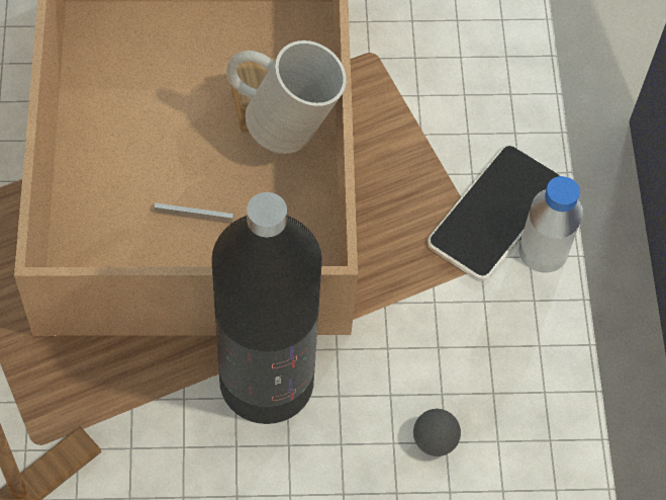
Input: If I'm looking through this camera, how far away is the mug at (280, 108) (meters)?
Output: 1.4 meters
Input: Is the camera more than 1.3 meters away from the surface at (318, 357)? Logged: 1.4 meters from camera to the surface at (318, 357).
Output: yes
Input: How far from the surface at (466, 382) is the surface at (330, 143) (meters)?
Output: 0.3 meters
